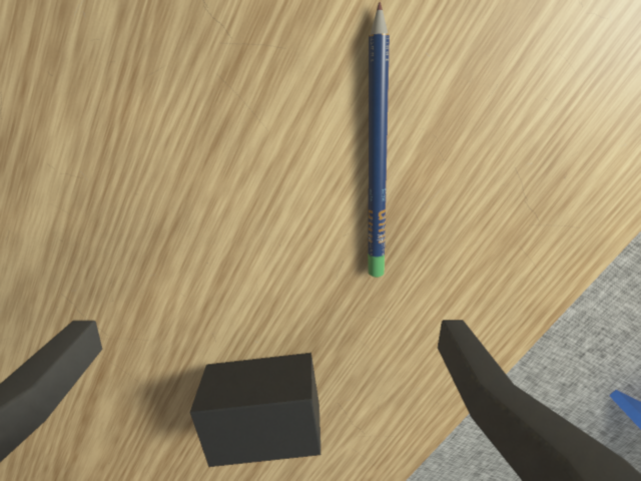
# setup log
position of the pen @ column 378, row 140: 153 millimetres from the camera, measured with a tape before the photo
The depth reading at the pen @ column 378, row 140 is 153 millimetres.
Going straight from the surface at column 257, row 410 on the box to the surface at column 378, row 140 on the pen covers 130 millimetres.
